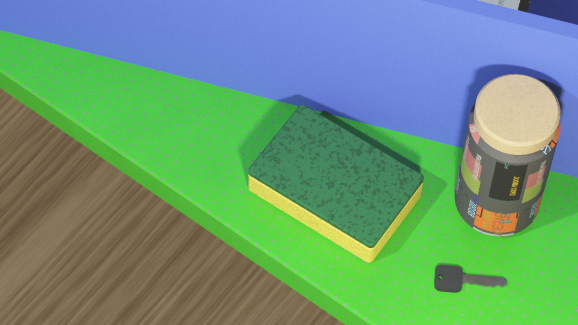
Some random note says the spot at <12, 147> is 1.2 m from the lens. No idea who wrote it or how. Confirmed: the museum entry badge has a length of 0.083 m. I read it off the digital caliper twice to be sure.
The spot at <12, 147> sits 2.3 m from the camera.
